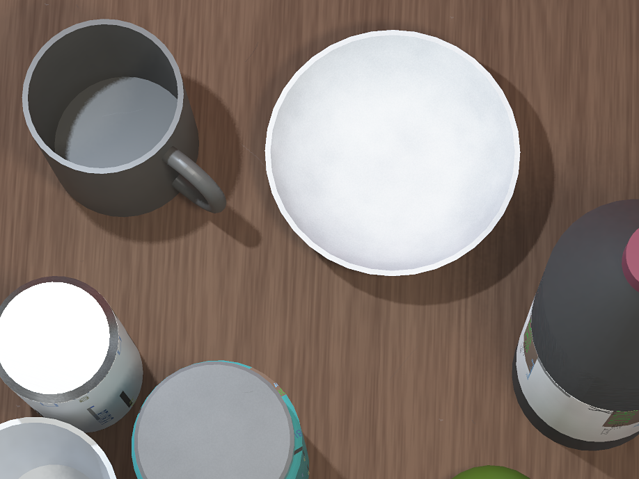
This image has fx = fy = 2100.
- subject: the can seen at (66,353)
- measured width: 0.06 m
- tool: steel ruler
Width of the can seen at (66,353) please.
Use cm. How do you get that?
True span ≈ 6.0 cm (from the question)
Answer: 6.0 cm
